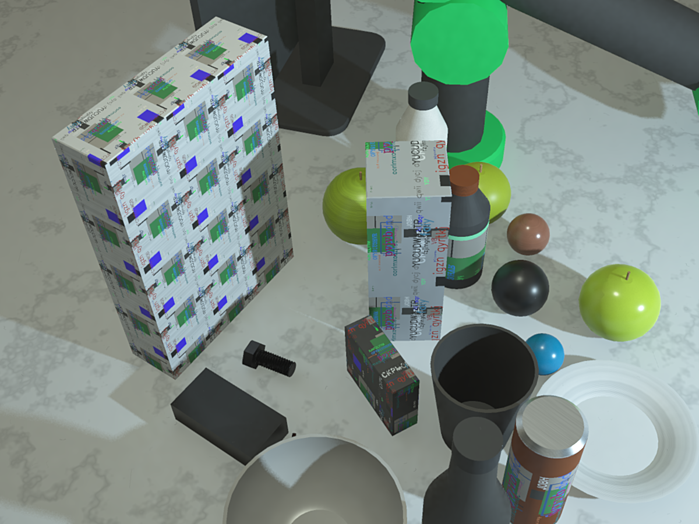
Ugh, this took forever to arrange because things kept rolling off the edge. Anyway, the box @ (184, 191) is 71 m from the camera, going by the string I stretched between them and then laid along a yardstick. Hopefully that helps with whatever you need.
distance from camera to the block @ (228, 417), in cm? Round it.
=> 77 centimetres.
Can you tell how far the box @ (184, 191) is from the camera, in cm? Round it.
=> About 71 centimetres, going by the photo. Is 71 m a typo?
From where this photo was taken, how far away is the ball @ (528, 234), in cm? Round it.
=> 89 centimetres.
